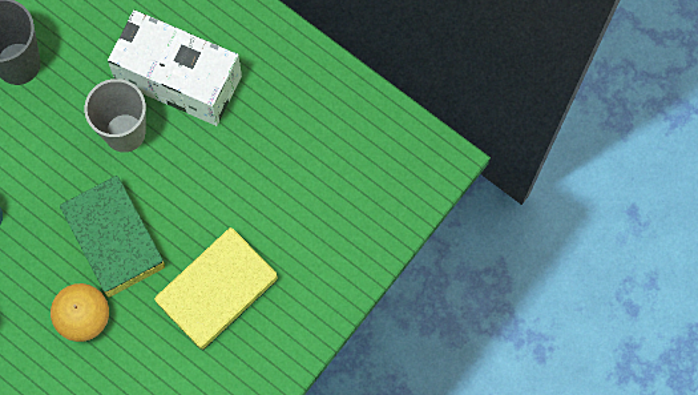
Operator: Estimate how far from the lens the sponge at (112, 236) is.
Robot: roughly 1.81 m
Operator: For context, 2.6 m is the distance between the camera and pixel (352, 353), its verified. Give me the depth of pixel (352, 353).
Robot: 2.6 m
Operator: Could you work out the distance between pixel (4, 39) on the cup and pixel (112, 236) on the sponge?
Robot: roughly 0.26 m
